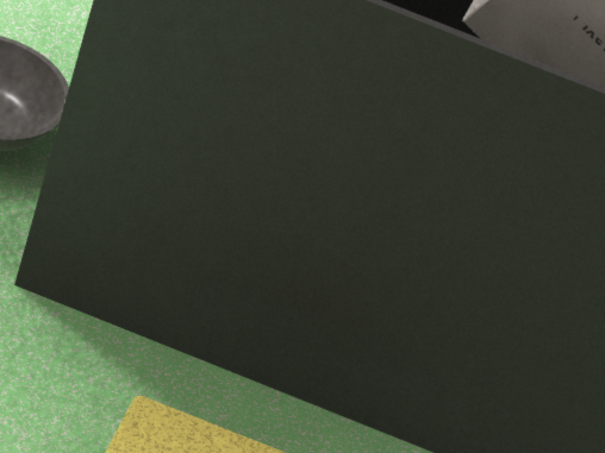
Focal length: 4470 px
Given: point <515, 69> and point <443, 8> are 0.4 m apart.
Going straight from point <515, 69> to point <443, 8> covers 0.4 m.
